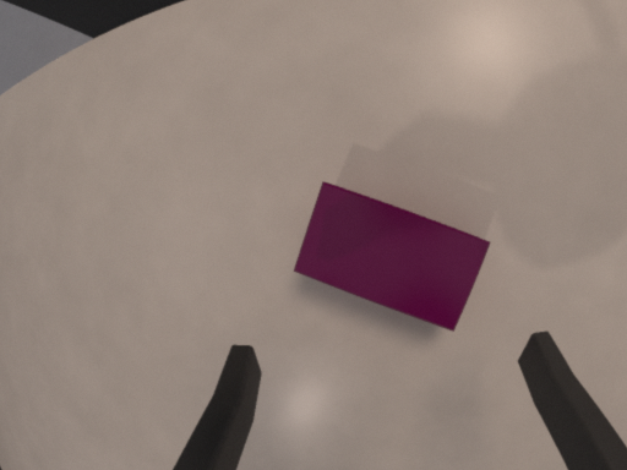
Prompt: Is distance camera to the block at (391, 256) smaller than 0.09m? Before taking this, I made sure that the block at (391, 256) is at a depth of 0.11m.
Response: No

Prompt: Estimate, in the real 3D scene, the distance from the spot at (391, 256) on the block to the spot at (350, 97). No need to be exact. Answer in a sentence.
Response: Measured in 3D, the distance from the spot at (391, 256) on the block to the spot at (350, 97) is 0.06m.

